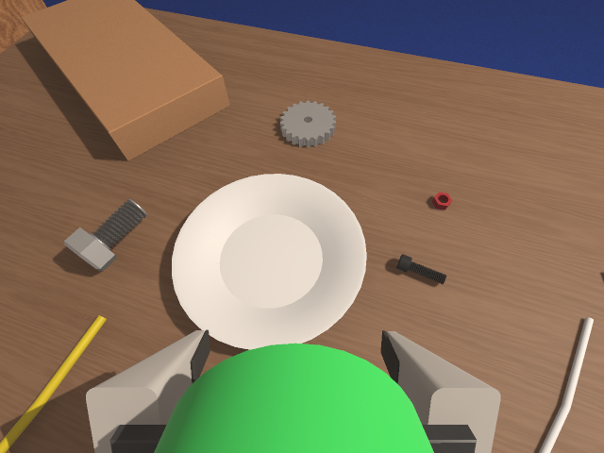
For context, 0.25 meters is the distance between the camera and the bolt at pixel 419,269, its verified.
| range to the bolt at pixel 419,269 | 0.25 meters |
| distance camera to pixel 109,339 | 0.239 meters |
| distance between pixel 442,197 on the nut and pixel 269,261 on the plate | 0.155 meters |
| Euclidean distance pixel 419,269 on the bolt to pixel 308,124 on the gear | 0.171 meters |
